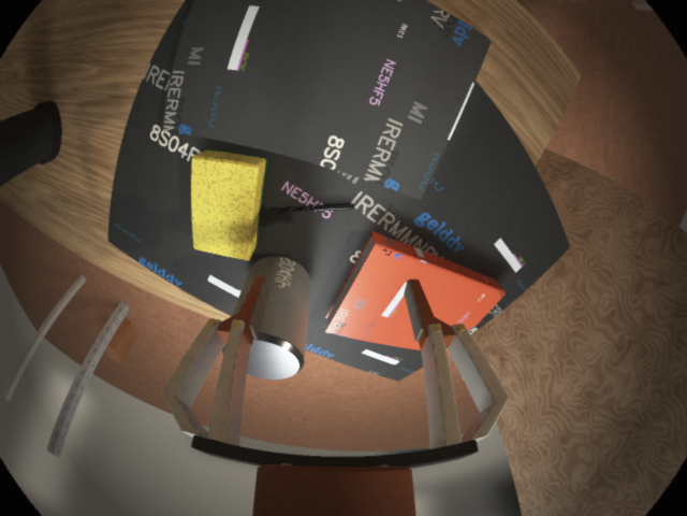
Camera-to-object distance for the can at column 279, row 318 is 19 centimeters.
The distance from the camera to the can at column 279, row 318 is 19 centimeters.
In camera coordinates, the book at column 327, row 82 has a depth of 14.7 centimeters.
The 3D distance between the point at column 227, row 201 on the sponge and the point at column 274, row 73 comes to 10.9 centimeters.
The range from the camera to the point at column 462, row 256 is 26.8 centimeters.
